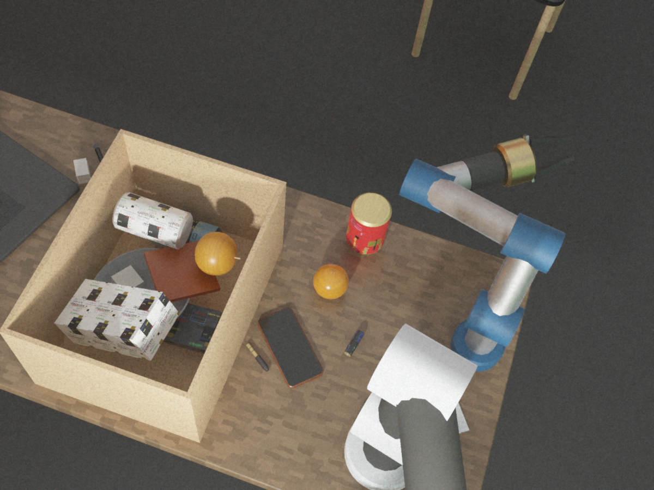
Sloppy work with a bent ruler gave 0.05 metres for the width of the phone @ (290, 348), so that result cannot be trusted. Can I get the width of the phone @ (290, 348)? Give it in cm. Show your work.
Distance ≈ 140.7 cm
Edges: (273, 355), (307, 338)
Size in pixels = √((307 − 273)² + (355 − 338)²) = 38 px
Focal length ≈ 790 px
True size = distance × size in pixels ÷ focal length = 140.7 × 38 ÷ 790 = 6.8 cm
